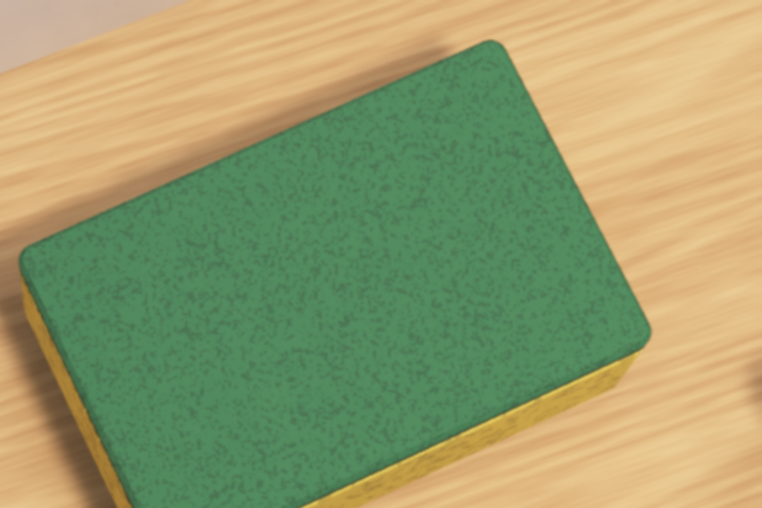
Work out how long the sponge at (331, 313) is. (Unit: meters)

0.106

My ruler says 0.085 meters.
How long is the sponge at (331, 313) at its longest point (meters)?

0.085

